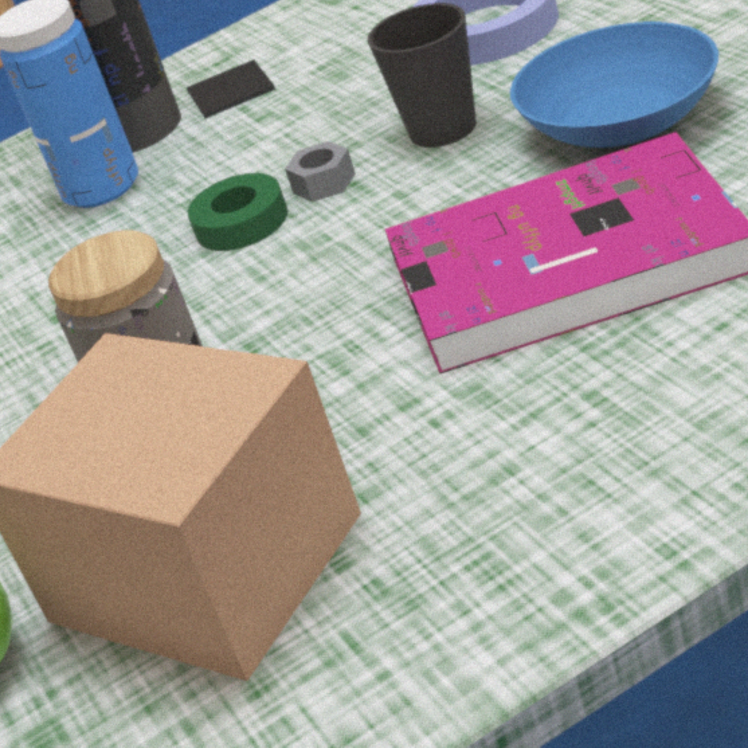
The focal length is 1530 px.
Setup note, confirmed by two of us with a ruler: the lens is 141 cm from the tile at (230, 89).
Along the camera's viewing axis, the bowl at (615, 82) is 119.3 cm out.
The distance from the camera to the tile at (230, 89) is 141 cm.
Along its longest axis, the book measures 21.6 cm.
